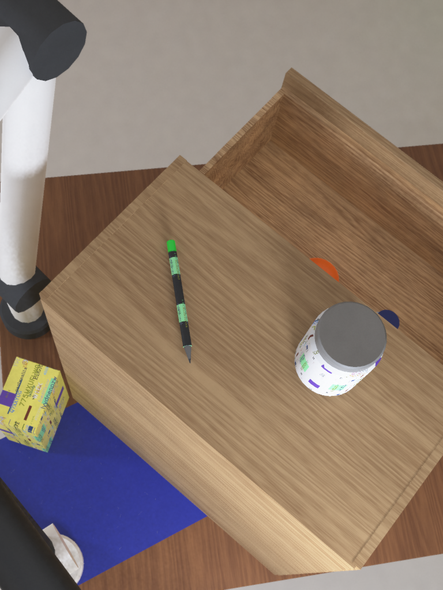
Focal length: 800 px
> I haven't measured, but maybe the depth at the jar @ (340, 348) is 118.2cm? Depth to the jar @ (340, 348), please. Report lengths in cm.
76.5cm
